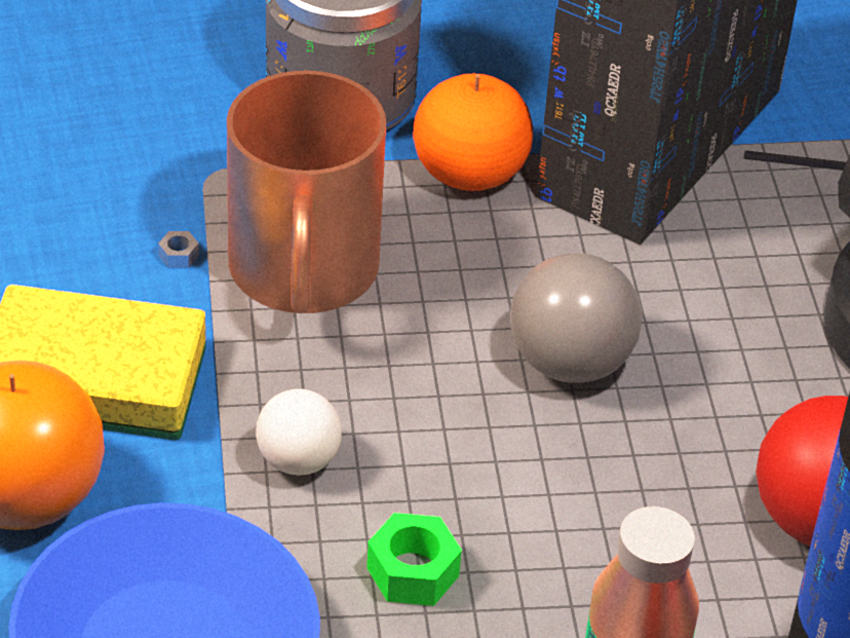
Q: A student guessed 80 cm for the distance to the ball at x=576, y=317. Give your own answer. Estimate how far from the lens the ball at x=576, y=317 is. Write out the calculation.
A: Physical span ≈ 6.5 cm
Edges: (529, 271), (621, 363)
Apparent span = √((621 − 529)² + (363 − 271)²) = 130 px
Focal length ≈ 2370 px
Depth = focal length × physical span / apparent span = 2370 × 6.5 / 130 = 118.5 cm
